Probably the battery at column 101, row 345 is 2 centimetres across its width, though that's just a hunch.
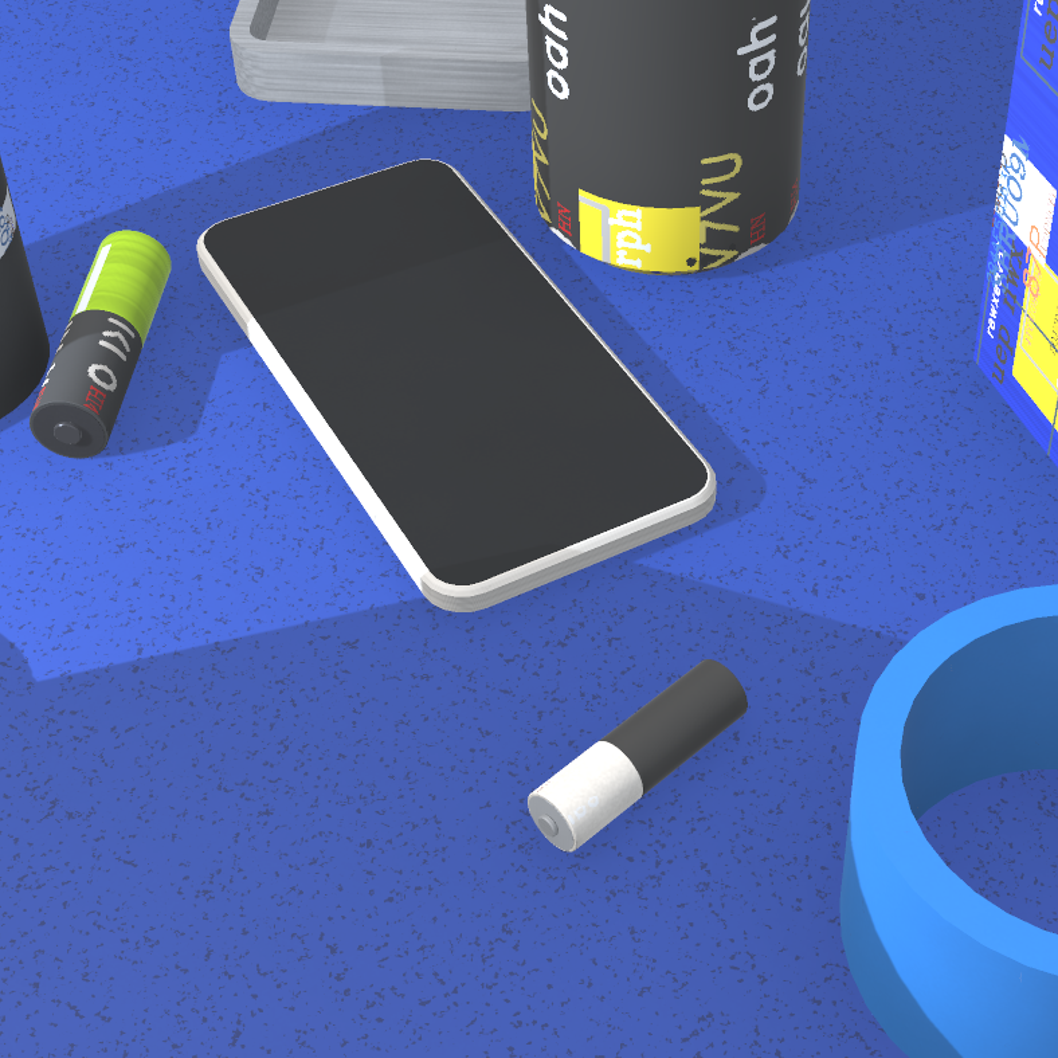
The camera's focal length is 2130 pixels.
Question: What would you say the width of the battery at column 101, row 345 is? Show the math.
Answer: Distance ≈ 50.8 cm
Opposite edges: (65, 330), (138, 357)
Size in pixels = √((138 − 65)² + (357 − 330)²) = 78 px
Physical size = distance × size in pixels / focal length = 50.8 × 78 / 2130 = 1.9 cm
